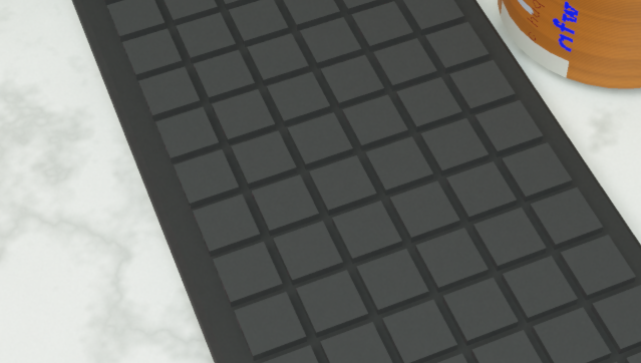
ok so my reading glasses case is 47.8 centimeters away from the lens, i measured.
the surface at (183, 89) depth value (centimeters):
40.7
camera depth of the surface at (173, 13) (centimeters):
42.8
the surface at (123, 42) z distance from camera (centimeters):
42
